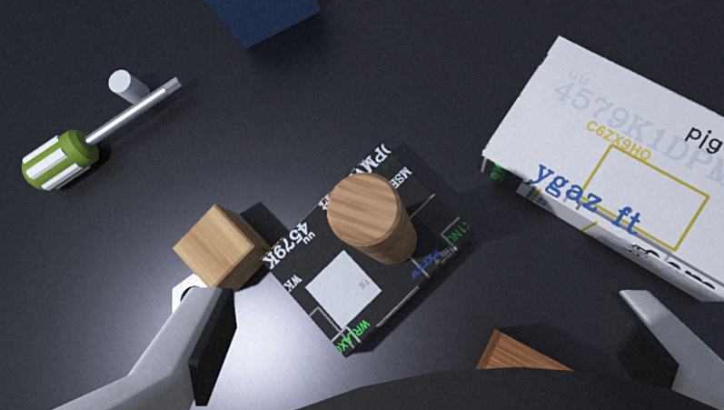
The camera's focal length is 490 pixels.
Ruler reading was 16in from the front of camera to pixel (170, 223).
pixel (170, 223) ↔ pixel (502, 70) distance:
12in.
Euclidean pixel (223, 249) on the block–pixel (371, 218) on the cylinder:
6in.
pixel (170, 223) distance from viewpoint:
16in.
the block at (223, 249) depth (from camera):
14in.
